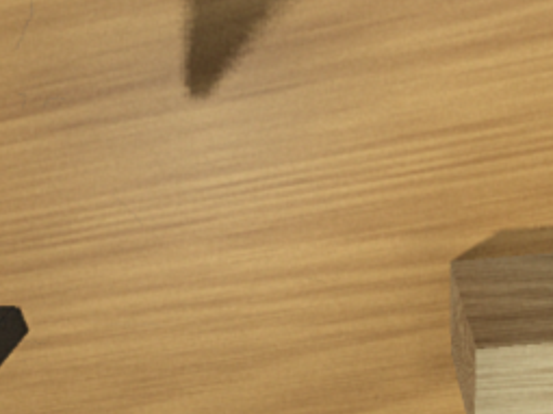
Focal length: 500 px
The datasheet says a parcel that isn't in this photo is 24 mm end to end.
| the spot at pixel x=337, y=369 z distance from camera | 191 mm |
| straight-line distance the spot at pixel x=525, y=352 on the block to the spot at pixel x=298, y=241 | 76 mm |
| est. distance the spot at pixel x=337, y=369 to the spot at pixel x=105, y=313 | 87 mm |
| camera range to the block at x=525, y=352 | 125 mm |
